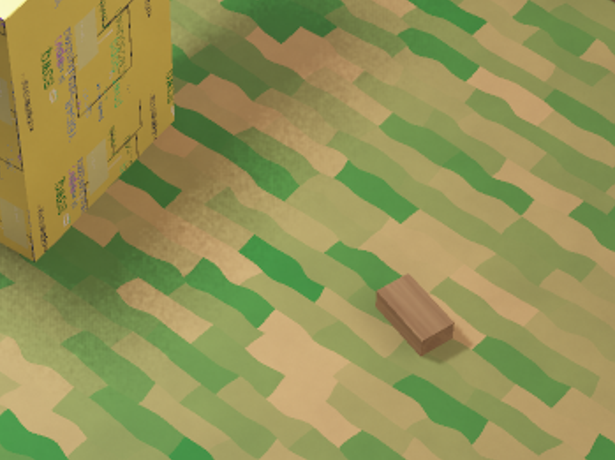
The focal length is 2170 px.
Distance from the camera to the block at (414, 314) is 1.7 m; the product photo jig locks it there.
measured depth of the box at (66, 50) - 1.6 m
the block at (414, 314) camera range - 1.7 m
